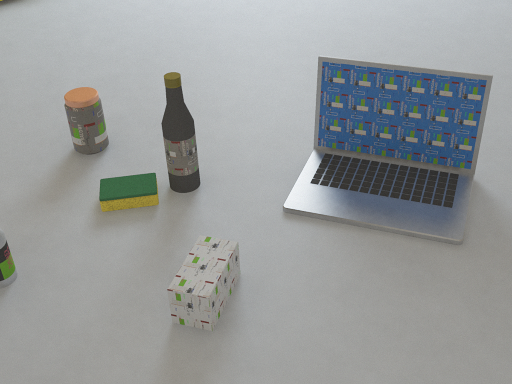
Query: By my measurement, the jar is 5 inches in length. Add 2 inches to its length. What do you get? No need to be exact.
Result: 7 inches
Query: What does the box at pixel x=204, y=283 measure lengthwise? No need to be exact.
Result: 5 inches
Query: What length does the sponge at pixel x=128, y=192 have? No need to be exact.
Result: 4 inches
